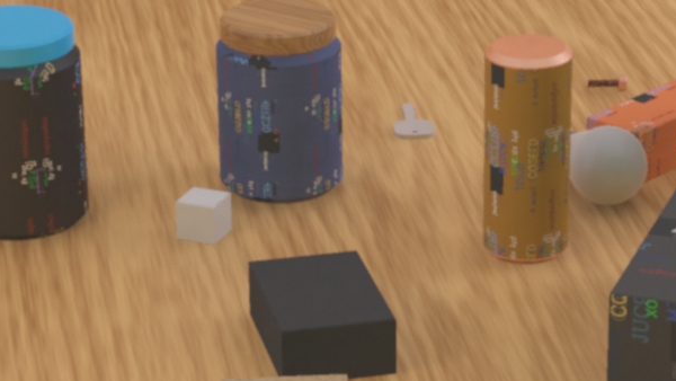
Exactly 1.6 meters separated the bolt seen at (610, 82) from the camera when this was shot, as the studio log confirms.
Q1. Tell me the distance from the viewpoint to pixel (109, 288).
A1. approx. 1.36 meters

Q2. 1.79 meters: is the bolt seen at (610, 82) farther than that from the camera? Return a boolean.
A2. false

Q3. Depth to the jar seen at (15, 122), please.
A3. approx. 1.38 meters

